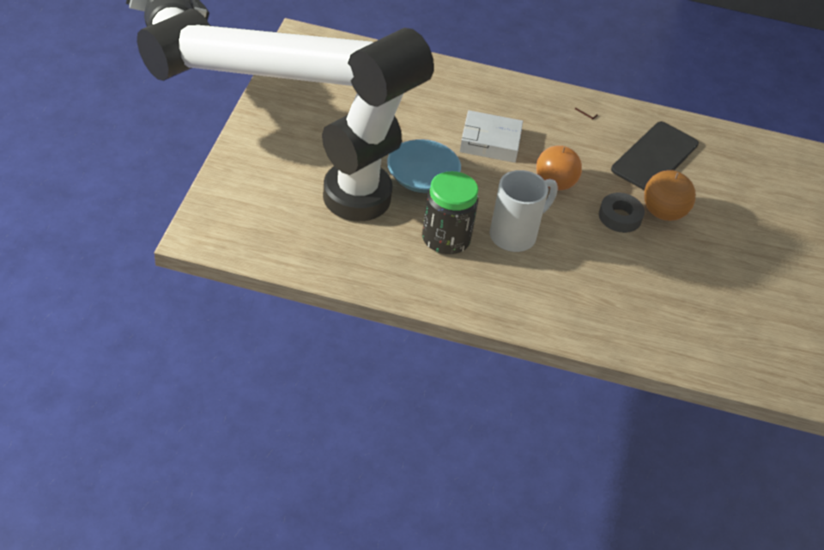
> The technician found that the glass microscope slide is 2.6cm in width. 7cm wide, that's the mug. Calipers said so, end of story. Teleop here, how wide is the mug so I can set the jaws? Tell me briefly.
I'll go with the given 7cm.
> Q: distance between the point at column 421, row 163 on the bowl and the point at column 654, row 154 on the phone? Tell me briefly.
38cm
